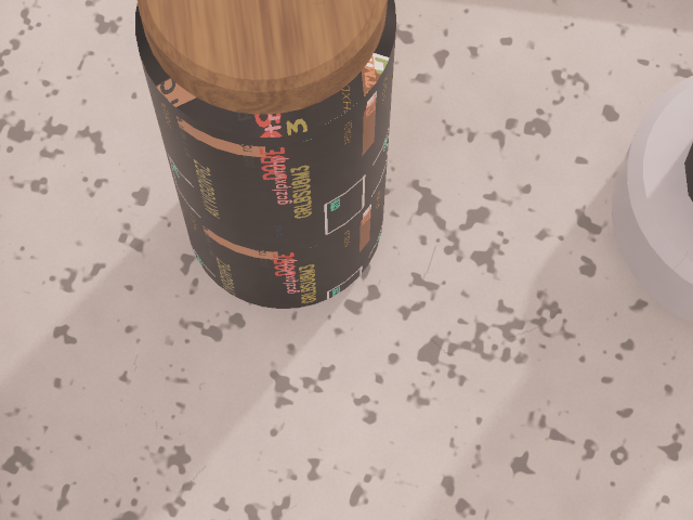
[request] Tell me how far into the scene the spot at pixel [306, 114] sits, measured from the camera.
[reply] 13.4 inches, roughly.
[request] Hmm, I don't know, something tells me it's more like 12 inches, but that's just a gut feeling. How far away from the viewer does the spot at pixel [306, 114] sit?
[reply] Somewhere near 13.4 inches.
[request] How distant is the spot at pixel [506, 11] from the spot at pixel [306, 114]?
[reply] That's roughly 7.1 inches.
